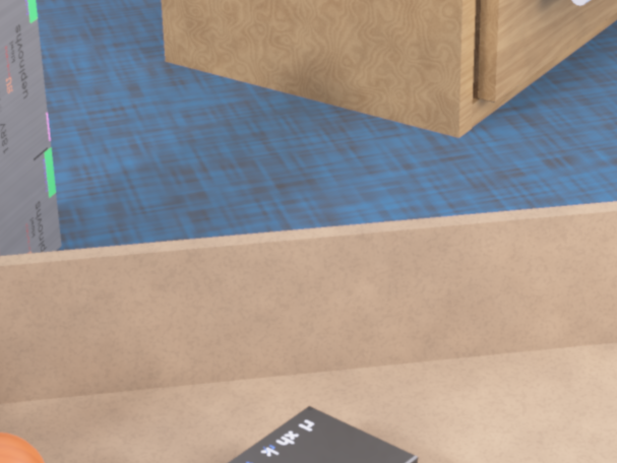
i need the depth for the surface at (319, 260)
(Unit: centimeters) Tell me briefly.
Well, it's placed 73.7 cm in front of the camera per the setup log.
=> Based on your figure, 73.7 cm.
